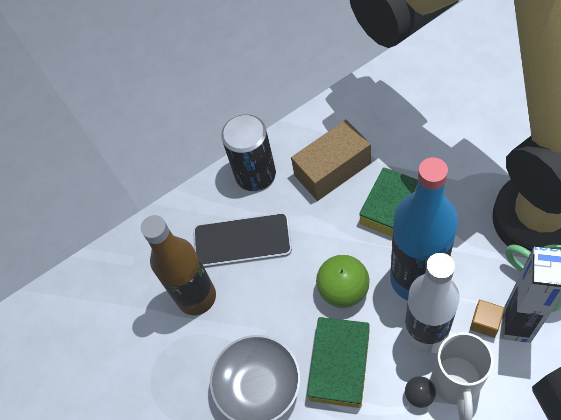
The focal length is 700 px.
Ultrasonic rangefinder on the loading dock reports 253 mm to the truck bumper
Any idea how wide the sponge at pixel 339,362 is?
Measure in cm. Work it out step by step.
Distance from the camera ~ 92.6 cm
Endpoints: (312, 359), (365, 365)
Span in pixels = sqrt((365 - 312)**2 + (365 - 359)**2) = 53 px
Physical span = distance from the camera * span in pixels / focal length = 92.6 * 53 / 700 = 7.0 cm
